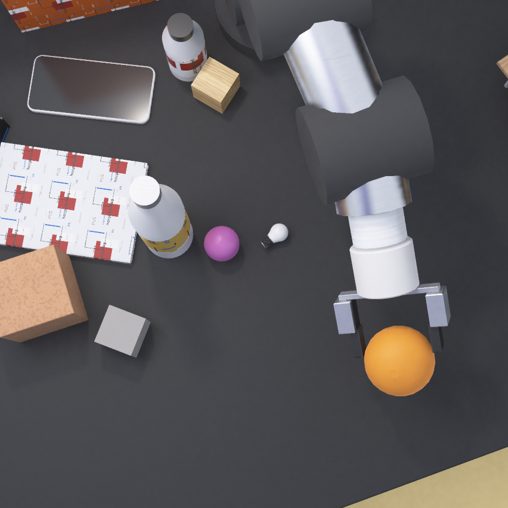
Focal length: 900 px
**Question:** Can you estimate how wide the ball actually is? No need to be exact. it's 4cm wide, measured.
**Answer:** 4cm

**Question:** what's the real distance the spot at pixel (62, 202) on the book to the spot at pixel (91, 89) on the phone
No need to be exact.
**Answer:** 14cm

